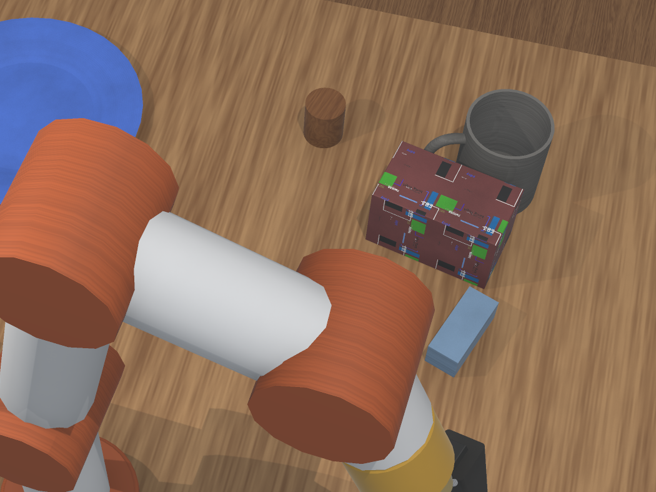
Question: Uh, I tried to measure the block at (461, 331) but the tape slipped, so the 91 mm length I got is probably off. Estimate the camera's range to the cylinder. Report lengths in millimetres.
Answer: About 1272 mm from the camera.

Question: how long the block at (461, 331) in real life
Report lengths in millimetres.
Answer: Maybe 77 mm.

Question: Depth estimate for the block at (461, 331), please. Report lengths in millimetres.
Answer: 1172 mm, roughly.

